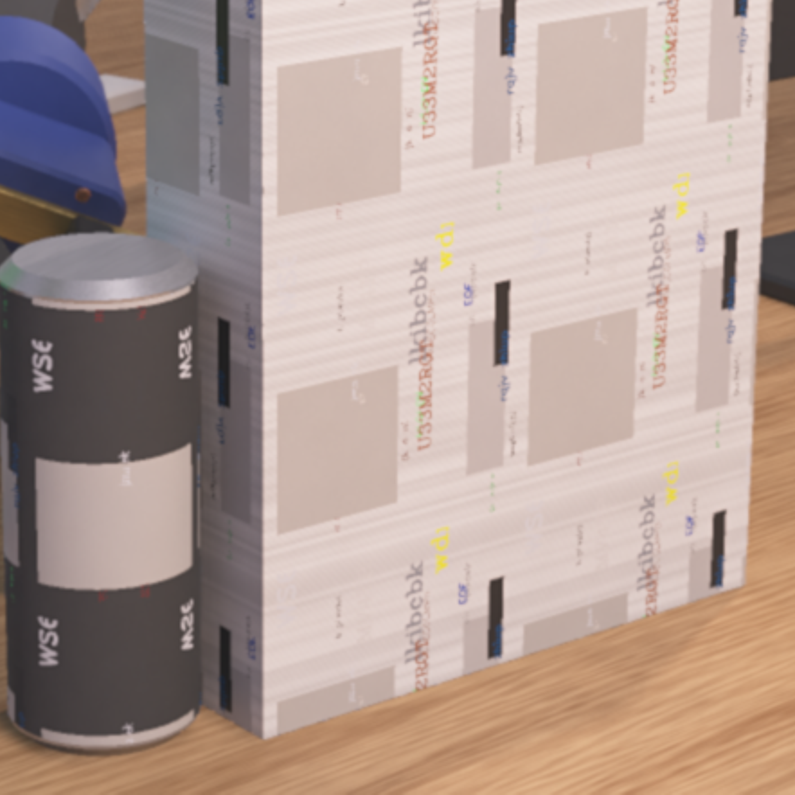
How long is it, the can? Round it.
14 centimetres, roughly.
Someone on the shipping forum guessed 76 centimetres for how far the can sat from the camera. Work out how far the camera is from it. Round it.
Close to 84 centimetres.
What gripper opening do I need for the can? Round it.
Around 5 centimetres across.
